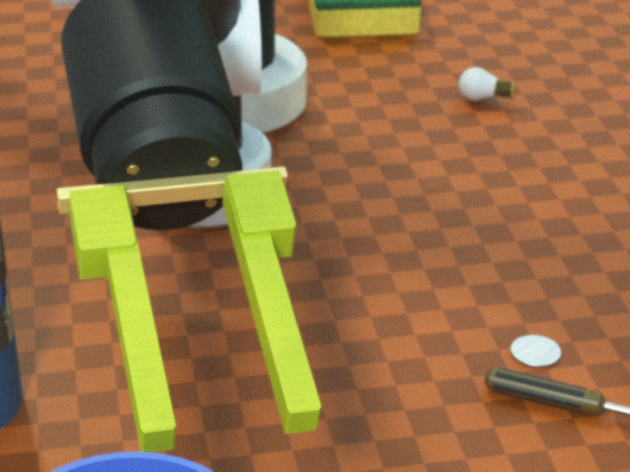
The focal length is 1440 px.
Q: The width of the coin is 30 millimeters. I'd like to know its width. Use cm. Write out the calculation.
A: Physical size = 3.0 cm, as given
There's nothing to calculate: the width is 3.0 cm.
